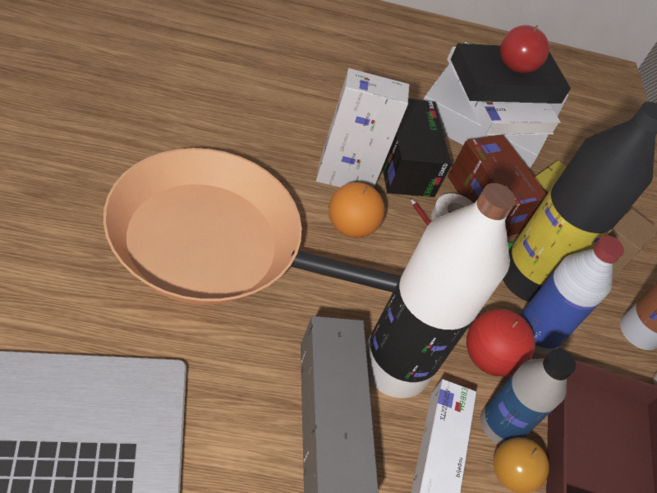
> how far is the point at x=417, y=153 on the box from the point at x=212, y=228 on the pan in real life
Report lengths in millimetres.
302 mm
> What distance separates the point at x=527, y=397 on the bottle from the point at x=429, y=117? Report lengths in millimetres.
461 mm
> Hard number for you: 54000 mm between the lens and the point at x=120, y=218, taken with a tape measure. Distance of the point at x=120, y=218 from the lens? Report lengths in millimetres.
54000 mm can't be right. It looks like about 910 mm.
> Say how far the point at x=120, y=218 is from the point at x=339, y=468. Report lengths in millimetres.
409 mm
